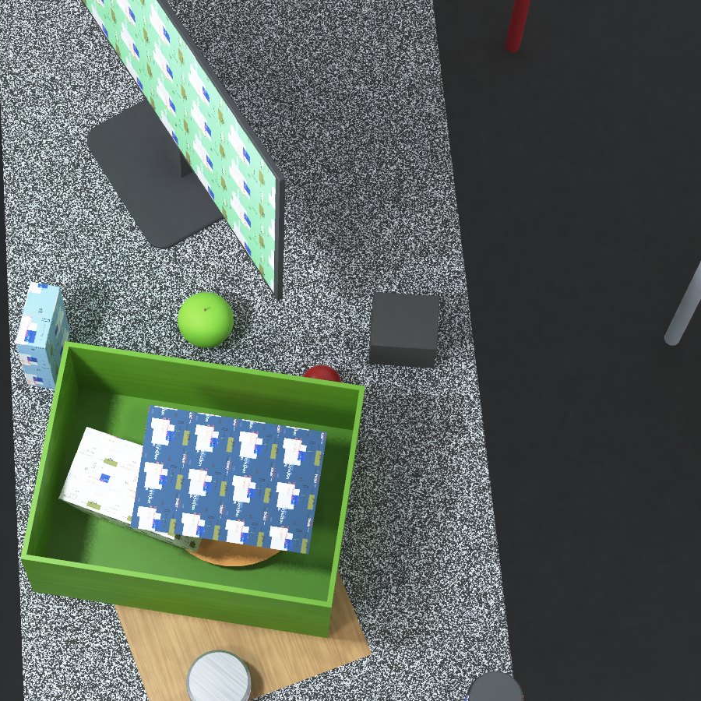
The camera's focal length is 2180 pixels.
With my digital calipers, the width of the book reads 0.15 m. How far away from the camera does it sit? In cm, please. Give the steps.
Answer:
Actual size ~ 15.0 cm (given)
Edge pixels: (219, 540), (238, 418)
Size in the image = sqrt((238 - 219)**2 + (540 - 418)**2) = 123 px
Distance from the camera = focal length * actual size / size in the image = 2180 * 15.0 / 123 = 265.9 cm
